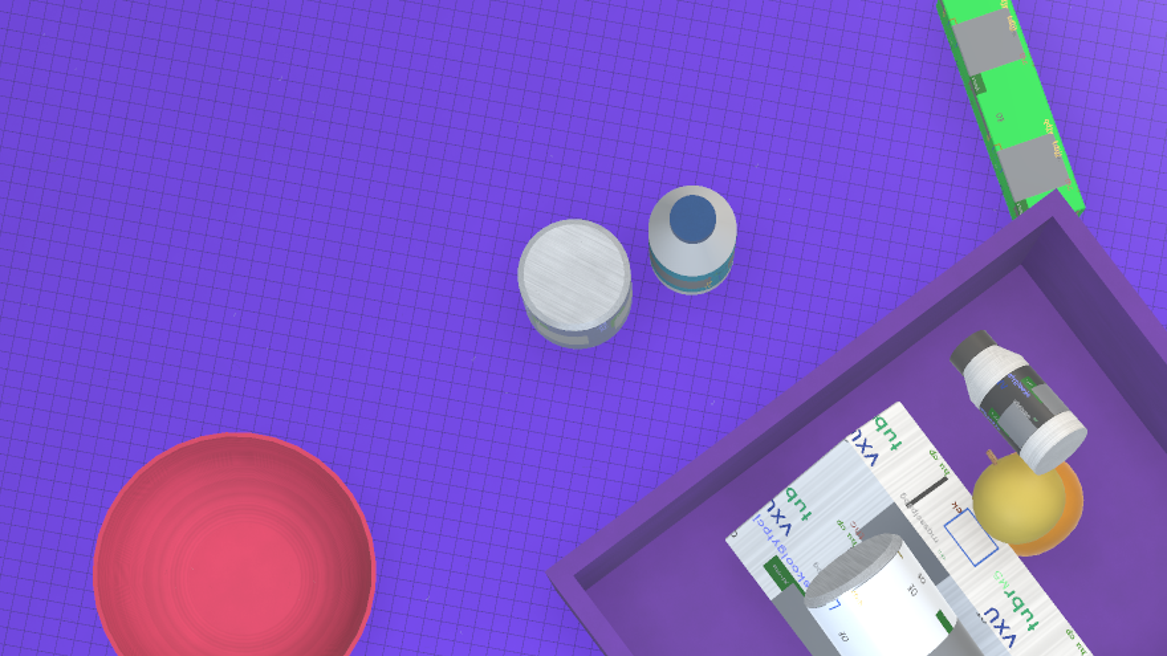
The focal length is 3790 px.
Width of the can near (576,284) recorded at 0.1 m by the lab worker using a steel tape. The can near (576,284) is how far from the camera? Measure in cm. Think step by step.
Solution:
Actual span = 10.0 cm (from the question)
Edges: (524, 301), (628, 266)
Apparent span = sqrt((628 - 524)^2 + (301 - 266)^2) = 110 px
Distance from the camera = focal length * actual span / apparent span = 3790 * 10.0 / 110 = 344.5 cm
